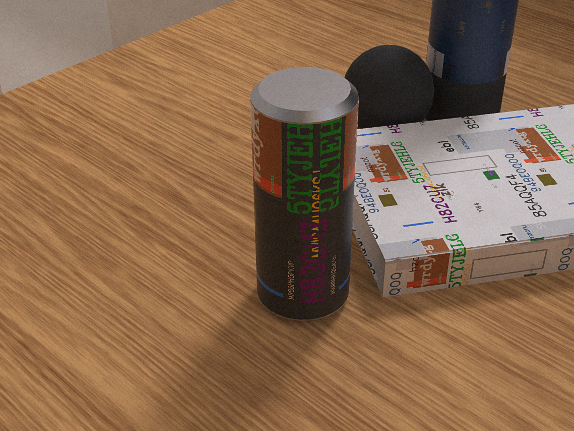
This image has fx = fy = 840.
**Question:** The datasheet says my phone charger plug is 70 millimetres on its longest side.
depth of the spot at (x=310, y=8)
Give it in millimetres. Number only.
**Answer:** 824

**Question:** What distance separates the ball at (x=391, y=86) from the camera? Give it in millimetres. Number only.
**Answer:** 583

